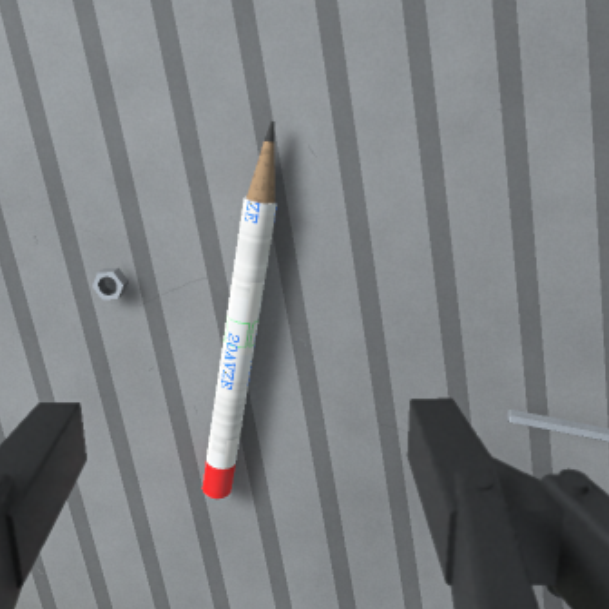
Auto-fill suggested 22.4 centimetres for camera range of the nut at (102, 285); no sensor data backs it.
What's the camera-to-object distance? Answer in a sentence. It's about 21.4 centimetres away.
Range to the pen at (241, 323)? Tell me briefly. 20.4 centimetres, roughly.
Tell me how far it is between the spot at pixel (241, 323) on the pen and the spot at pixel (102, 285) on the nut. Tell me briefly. Just about 5.1 centimetres.
